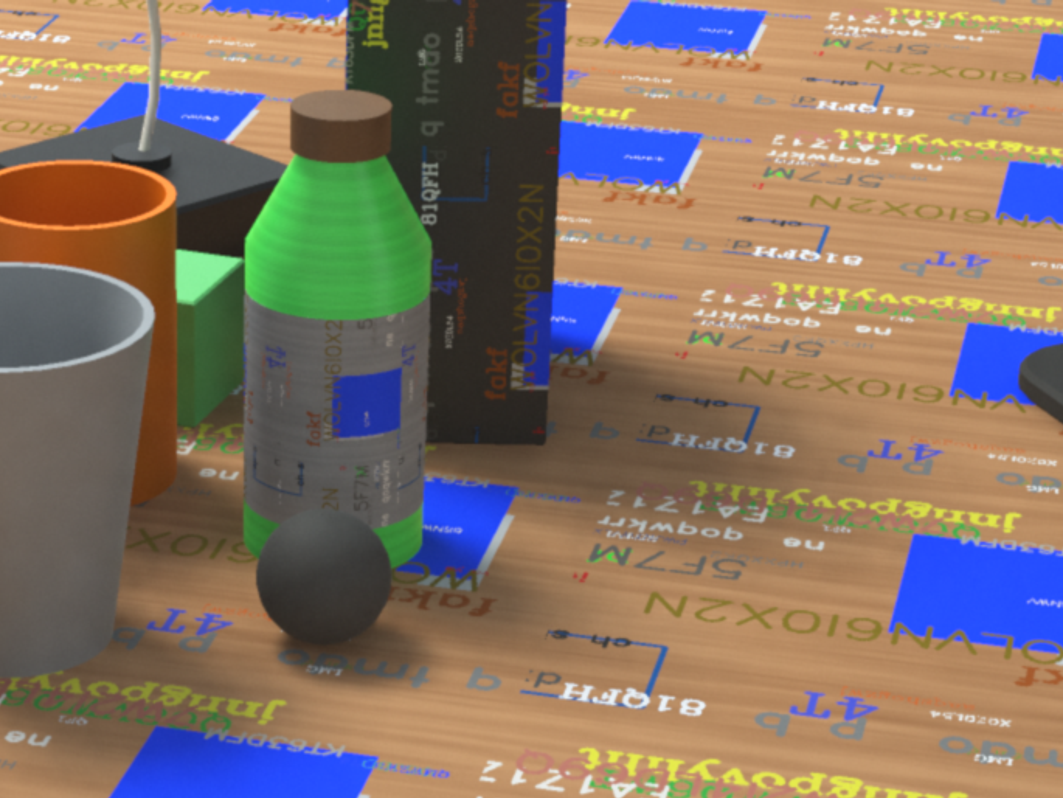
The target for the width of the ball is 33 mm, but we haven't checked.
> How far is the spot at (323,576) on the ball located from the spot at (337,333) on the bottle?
79 mm.
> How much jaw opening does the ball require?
39 mm.
